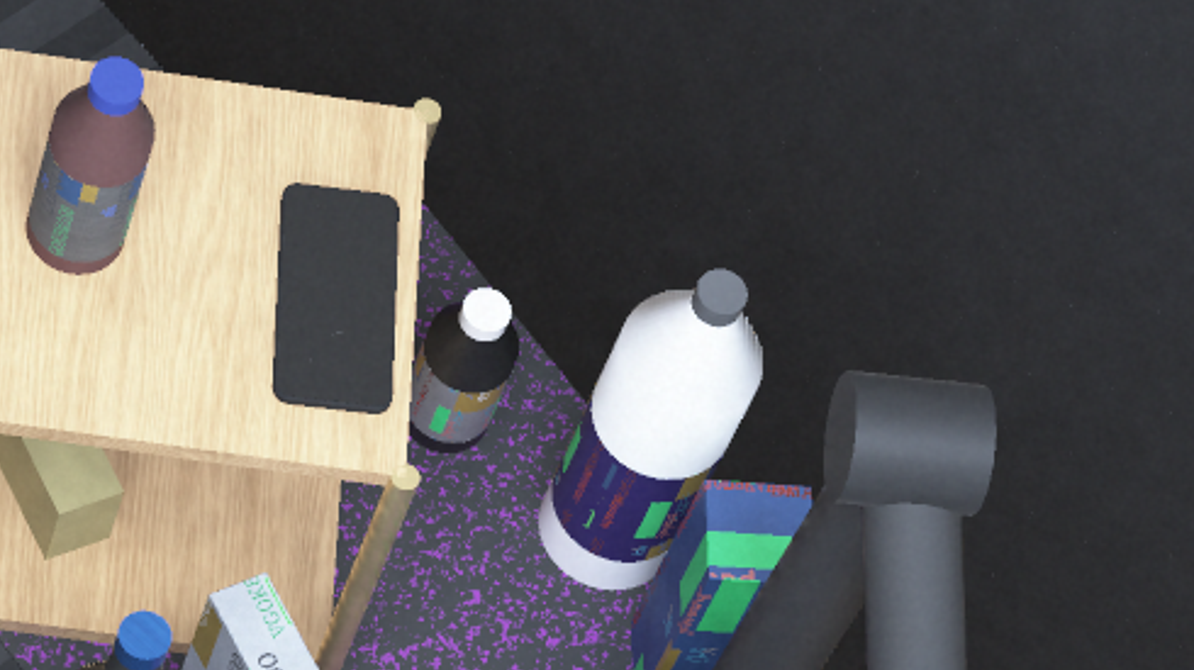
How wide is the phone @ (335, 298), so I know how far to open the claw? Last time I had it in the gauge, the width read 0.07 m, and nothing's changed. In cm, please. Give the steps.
Real size = 7.0 cm (as stated)
There's nothing to calculate: the width is 7.0 cm.
